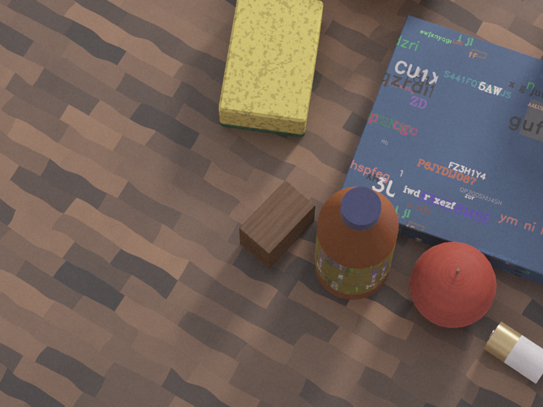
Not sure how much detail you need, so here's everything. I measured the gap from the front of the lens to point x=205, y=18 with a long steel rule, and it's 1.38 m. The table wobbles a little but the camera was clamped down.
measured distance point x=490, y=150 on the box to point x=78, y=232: 0.33 m
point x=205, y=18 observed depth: 1.38 m
